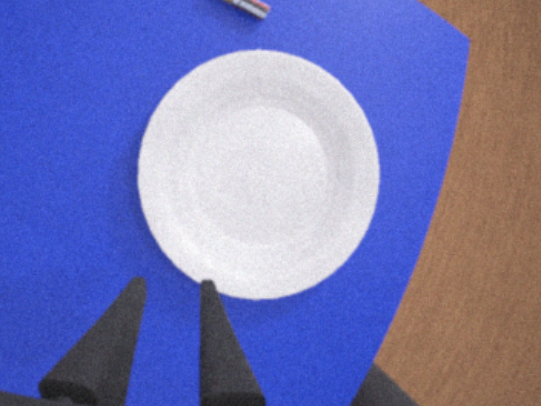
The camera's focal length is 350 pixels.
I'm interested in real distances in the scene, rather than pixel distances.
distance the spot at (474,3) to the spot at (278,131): 1849 millimetres
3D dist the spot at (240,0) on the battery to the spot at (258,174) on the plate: 144 millimetres
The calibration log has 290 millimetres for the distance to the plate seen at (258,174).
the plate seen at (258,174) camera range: 290 millimetres
